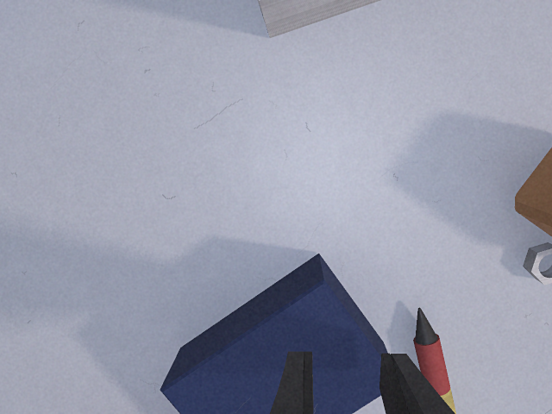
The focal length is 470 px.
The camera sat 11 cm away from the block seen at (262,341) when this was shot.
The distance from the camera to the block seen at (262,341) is 11 cm.
